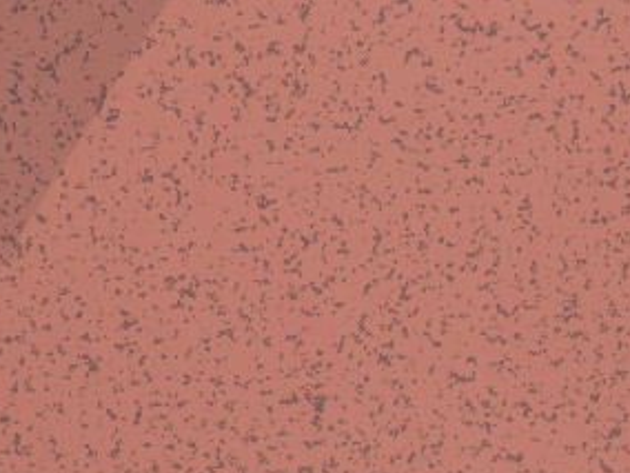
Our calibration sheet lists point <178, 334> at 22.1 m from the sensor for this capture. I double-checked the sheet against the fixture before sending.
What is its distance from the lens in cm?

I think there's been a mix-up: it looks like 22.1 centimetres, not 22.1 m.

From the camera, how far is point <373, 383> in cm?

~23 centimetres.

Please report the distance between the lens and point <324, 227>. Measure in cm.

~22.7 centimetres.

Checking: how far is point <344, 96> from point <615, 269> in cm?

~9.3 centimetres.

